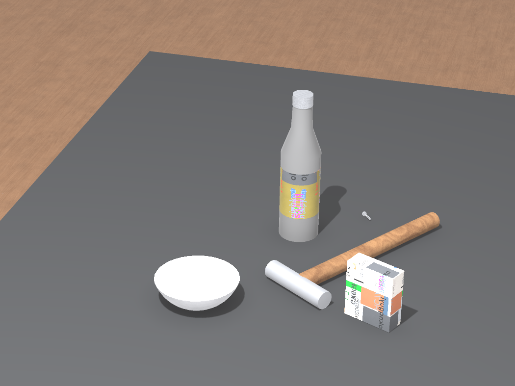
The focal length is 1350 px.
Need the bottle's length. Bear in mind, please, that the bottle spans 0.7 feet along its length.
0.7 feet

